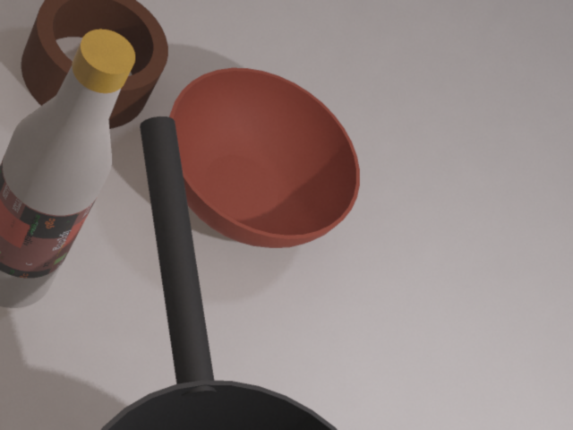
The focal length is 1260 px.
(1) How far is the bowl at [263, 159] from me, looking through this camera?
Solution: The bowl at [263, 159] sits about 0.978 m away.
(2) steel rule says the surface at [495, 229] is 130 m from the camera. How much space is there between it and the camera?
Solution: About 1.045 m, going by the photo. Is 130 m a typo?
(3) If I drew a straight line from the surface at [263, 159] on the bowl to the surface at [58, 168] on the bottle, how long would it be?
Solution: Close to 0.289 m.
